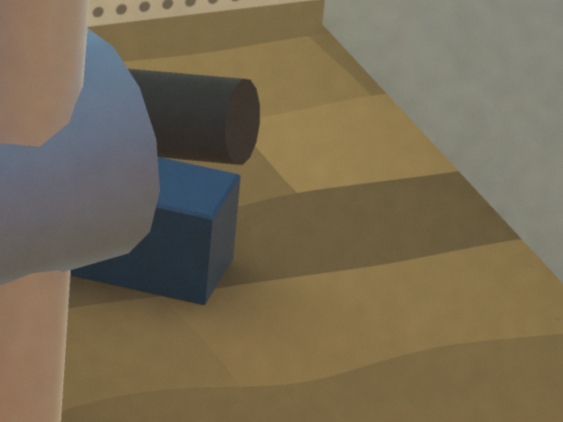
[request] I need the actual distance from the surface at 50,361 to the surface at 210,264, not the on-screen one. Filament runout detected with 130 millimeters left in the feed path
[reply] around 245 millimeters
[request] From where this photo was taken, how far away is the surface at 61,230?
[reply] around 752 millimeters
